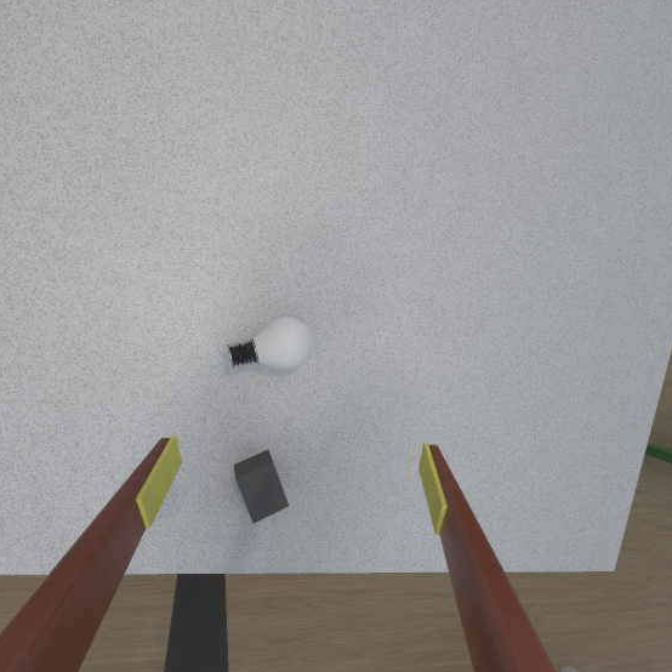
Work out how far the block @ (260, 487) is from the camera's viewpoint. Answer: 36.6 cm
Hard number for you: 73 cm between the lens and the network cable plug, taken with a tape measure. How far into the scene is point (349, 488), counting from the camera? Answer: 43.7 cm
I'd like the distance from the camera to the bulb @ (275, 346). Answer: 34.1 cm
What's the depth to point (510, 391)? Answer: 50.4 cm
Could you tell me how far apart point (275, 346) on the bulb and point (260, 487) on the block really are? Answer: 15 cm
